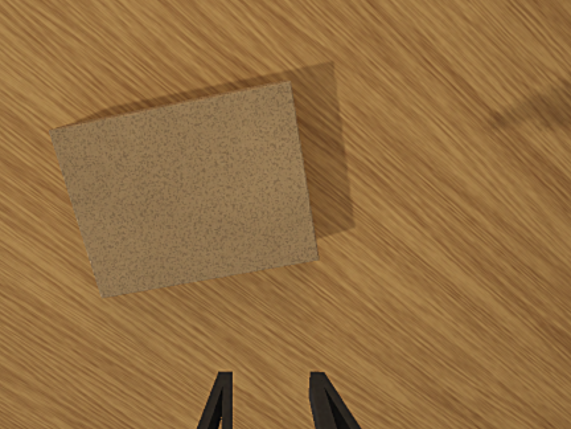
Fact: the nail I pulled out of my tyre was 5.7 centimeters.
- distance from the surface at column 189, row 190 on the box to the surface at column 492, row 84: 17.3 centimeters
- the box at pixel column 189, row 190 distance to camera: 19.8 centimeters
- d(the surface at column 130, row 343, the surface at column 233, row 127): 16.2 centimeters
